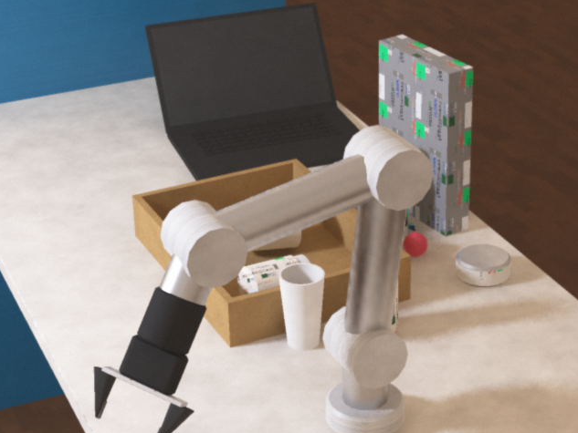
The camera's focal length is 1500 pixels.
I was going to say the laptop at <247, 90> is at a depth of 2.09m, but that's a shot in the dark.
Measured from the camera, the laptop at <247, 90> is 2.92m away.
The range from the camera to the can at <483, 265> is 2.32m.
